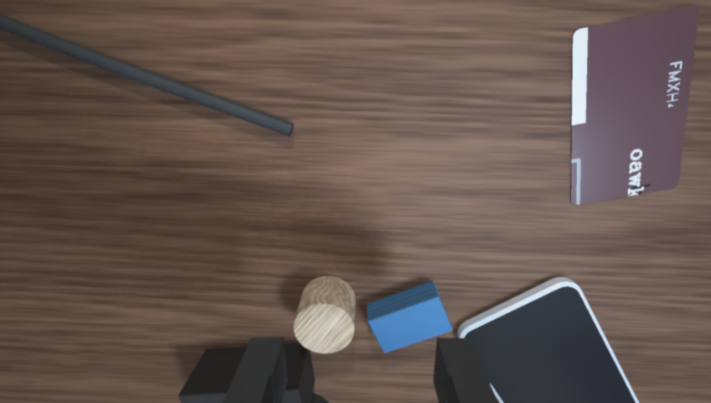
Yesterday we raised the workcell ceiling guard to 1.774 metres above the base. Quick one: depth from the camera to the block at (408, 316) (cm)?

about 18.8 cm

